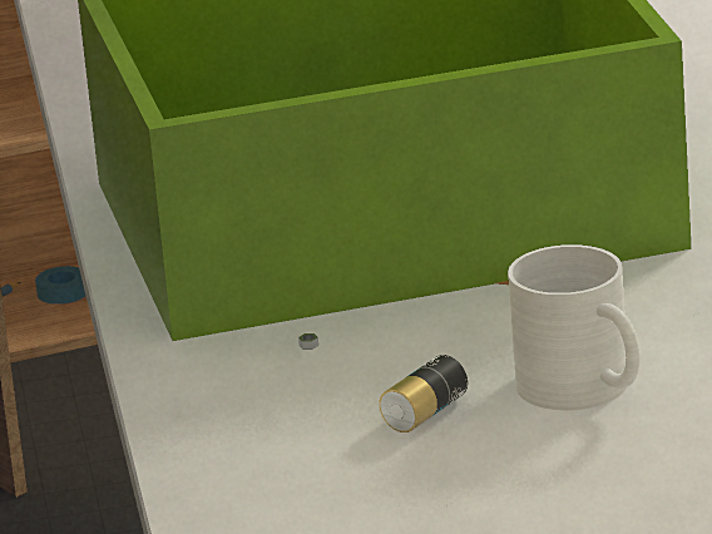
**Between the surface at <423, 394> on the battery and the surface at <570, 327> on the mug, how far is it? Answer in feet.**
Approximately 0.4 feet.

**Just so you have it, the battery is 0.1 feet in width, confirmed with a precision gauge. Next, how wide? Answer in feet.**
0.1 feet.

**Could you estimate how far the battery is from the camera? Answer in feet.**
Approximately 8.5 feet.

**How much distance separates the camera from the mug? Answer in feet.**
Approximately 8.5 feet.

